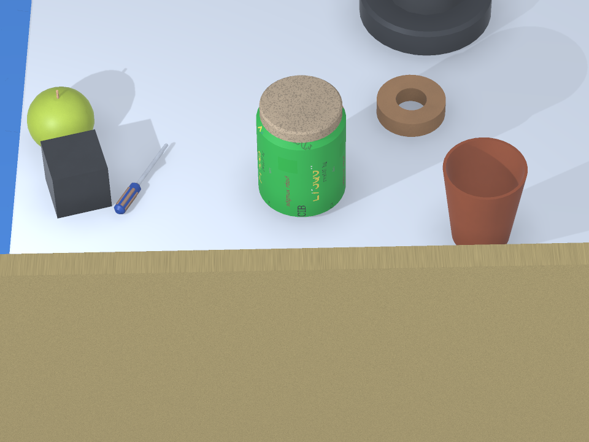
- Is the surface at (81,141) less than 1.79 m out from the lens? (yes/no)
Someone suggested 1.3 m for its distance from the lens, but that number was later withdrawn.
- no
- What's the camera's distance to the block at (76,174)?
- 2.29 m
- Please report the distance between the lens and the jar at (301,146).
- 2.24 m
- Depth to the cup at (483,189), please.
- 2.3 m
